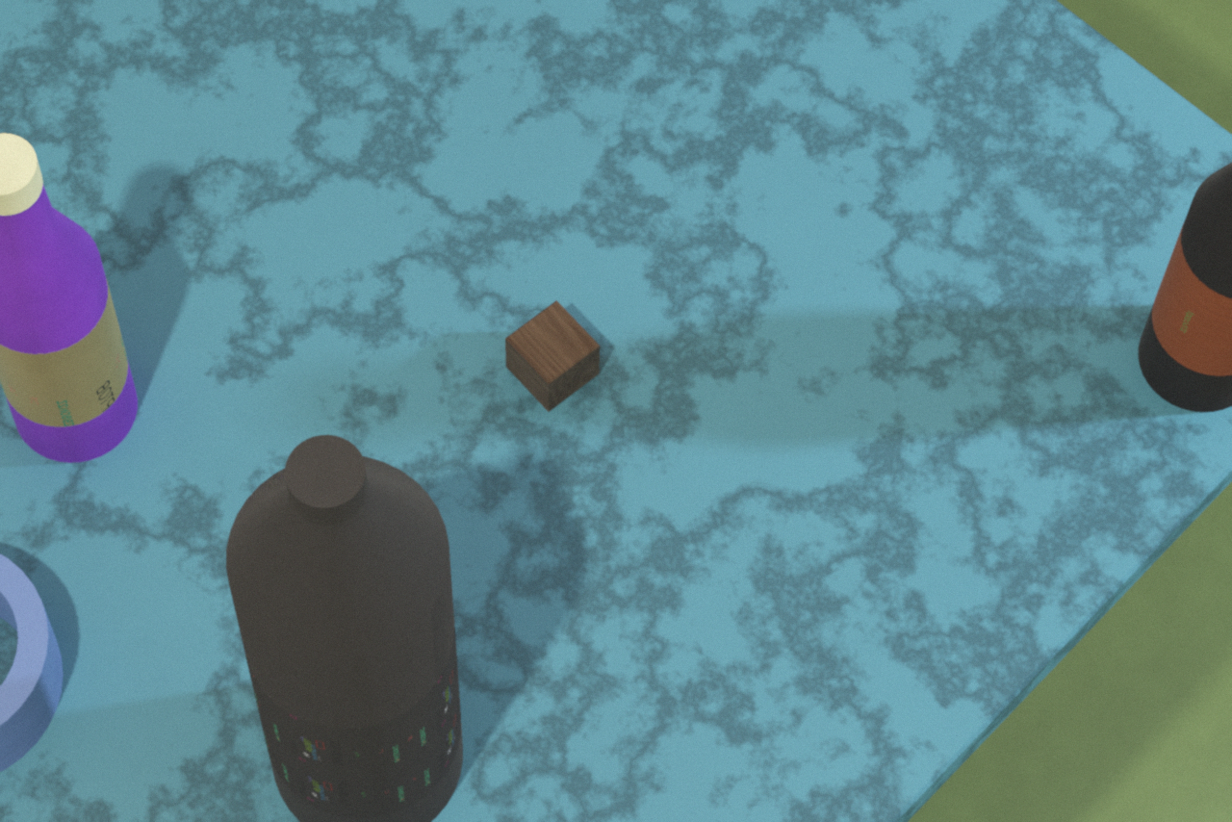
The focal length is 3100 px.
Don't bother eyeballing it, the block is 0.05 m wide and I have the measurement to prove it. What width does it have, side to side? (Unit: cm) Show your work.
Physical size = 5.0 cm, as given
Answer: 5.0 cm
